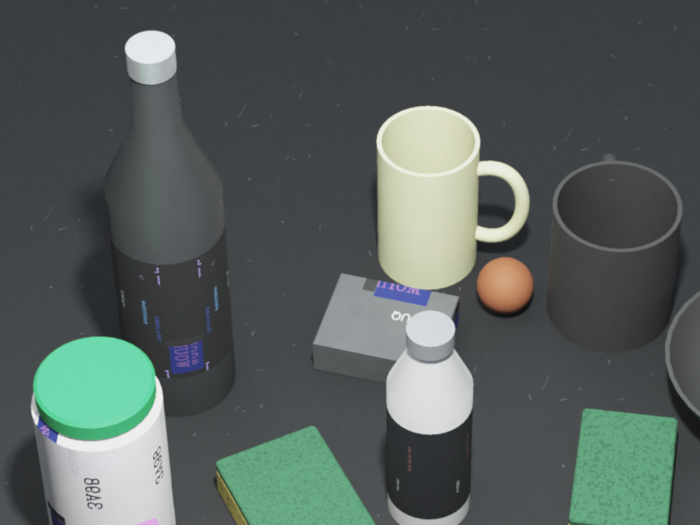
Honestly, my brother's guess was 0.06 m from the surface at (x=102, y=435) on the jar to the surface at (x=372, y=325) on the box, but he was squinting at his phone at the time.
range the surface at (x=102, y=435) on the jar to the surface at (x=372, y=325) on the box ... 0.28 m
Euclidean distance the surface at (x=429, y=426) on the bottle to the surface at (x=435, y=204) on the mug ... 0.22 m
